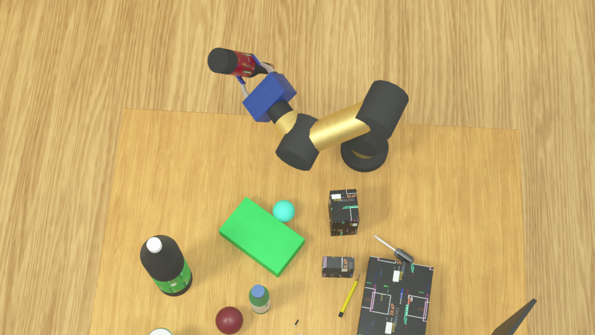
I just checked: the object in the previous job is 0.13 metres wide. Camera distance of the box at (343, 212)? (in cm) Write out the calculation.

Physical size ≈ 7.0 cm
Edges: (328, 213), (357, 211)
Size in pixels = sqrt((357 - 328)^2 + (213 - 211)^2) = 29 px
Focal length ≈ 810 px
Distance = focal length * physical size / size in pixels = 810 * 7.0 / 29 = 195.5 cm
